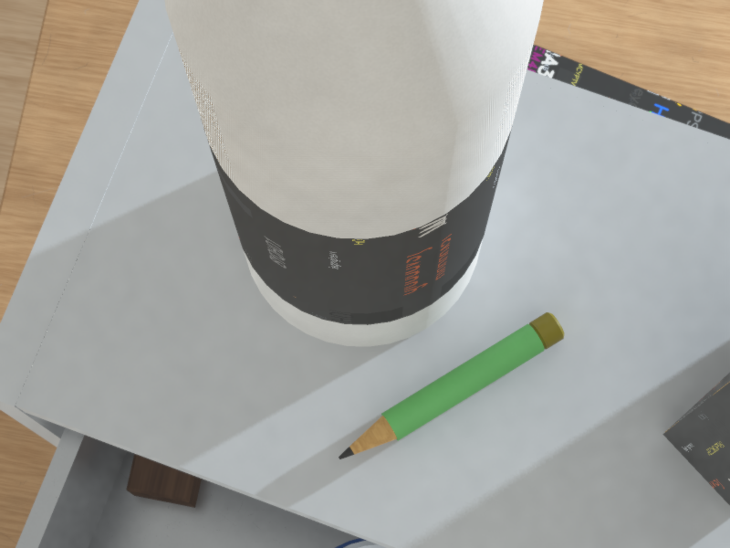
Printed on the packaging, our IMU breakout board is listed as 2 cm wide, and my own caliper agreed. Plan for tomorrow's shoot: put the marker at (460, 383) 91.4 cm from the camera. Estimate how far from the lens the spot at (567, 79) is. Approximately 119.8 cm.
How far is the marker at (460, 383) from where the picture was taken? Approximately 57.1 cm.
